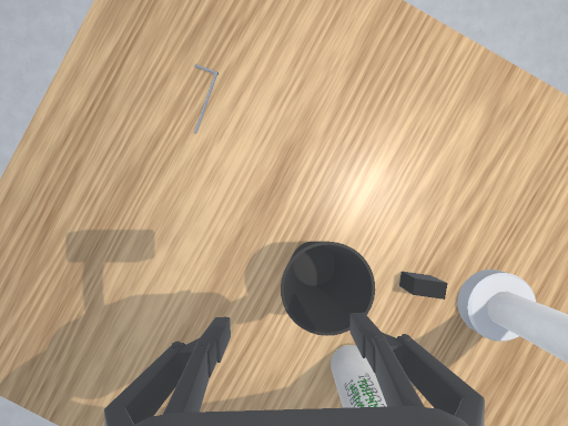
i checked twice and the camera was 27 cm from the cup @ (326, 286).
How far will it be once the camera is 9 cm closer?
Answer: Going by the figure you gave, it's 18 cm.
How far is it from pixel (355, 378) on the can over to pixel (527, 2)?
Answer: I get 155 cm.
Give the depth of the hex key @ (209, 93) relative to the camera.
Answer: The camera is 27 cm from the hex key @ (209, 93).
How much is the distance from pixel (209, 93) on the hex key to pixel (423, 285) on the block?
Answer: 33 cm
